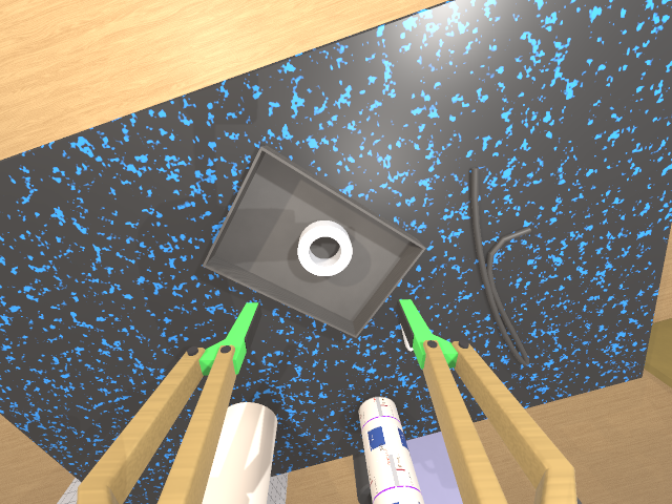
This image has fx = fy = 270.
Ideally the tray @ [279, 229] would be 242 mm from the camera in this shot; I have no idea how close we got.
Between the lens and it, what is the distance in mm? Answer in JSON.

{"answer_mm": 277}

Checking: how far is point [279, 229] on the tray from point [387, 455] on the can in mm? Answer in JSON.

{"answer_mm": 278}

